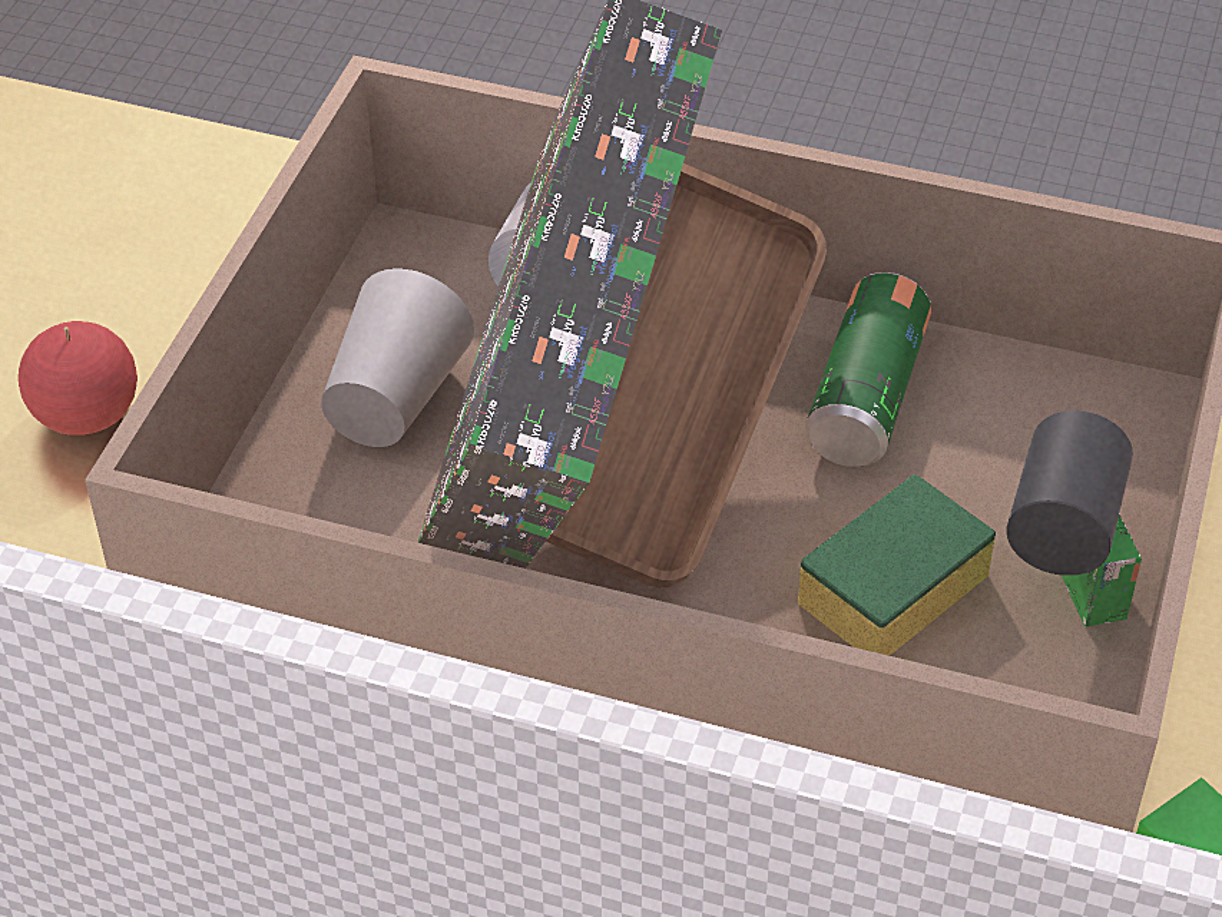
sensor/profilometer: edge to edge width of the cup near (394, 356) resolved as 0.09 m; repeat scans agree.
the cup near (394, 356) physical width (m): 0.09
